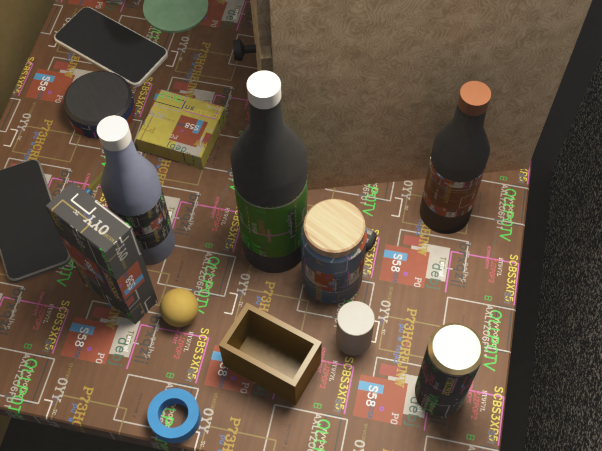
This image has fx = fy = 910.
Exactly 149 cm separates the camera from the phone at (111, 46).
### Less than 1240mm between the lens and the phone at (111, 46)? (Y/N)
N

